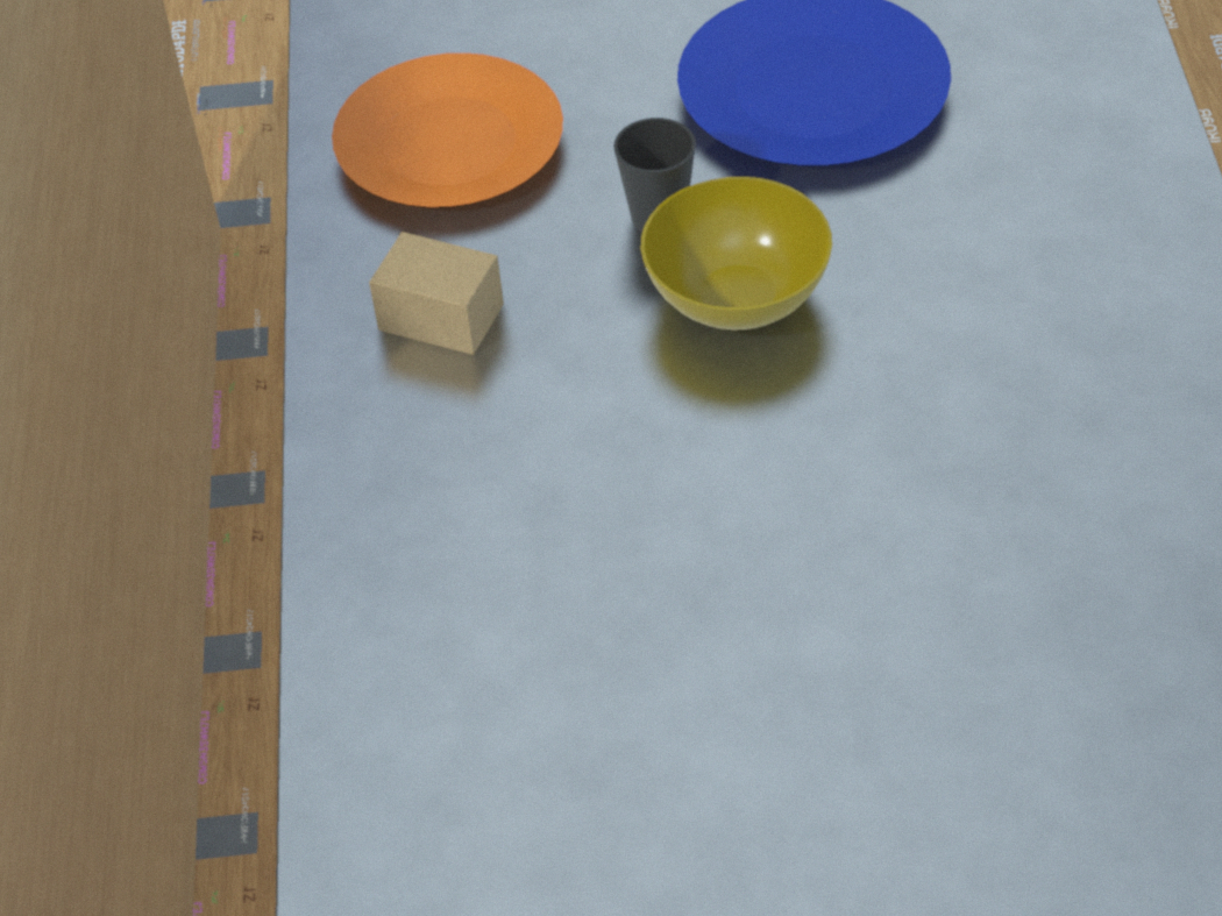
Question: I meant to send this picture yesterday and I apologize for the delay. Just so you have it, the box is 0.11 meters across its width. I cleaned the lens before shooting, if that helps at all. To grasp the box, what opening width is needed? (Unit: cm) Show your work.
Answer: Real size ~ 11.0 cm (from the question)
There's nothing to calculate: the width is 11.0 cm.
